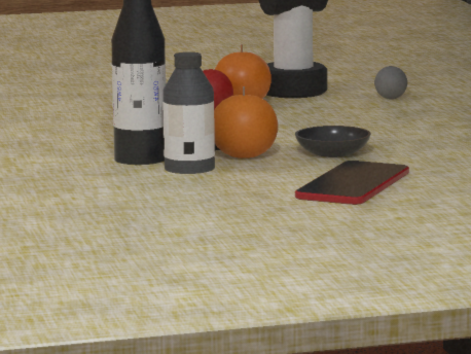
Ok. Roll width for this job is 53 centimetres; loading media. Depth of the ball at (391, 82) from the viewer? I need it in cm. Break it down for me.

True size ≈ 4.1 cm
Opposite edges: (374, 82), (406, 82)
Size in the image = 406 - 374 = 32 px
Focal length ≈ 2100 px
Depth = focal length · true size / size in the image = 2100 · 4.1 / 32 = 269.1 cm
